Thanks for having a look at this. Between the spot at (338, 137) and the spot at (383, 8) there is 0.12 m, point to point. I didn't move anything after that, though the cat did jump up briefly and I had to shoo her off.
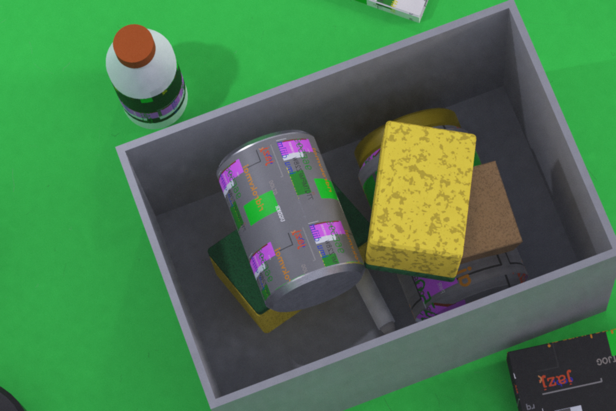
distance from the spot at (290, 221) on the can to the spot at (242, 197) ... 0.04 m
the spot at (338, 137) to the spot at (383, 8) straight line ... 0.12 m
